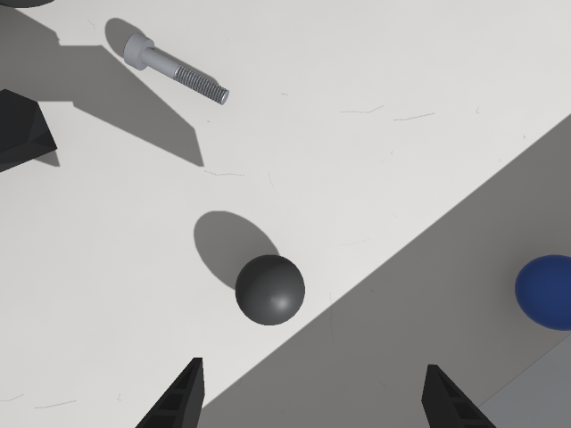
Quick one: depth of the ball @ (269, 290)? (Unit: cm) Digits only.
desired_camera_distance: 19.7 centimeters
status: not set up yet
21.2
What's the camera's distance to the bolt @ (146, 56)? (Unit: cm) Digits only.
23.2
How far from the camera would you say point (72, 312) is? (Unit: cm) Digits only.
25
